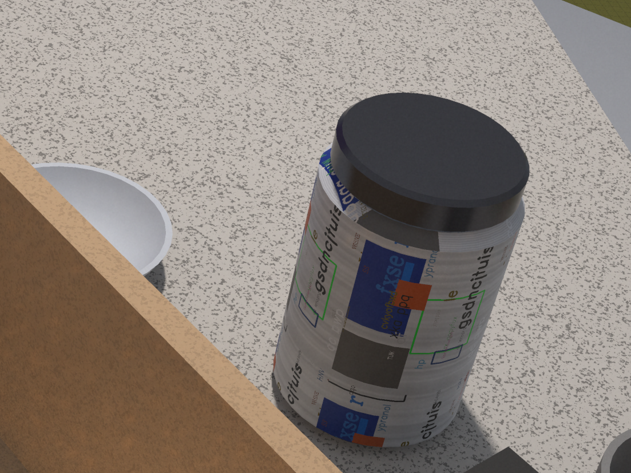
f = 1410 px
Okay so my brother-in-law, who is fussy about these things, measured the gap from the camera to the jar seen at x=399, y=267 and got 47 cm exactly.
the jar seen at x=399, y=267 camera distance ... 47 cm
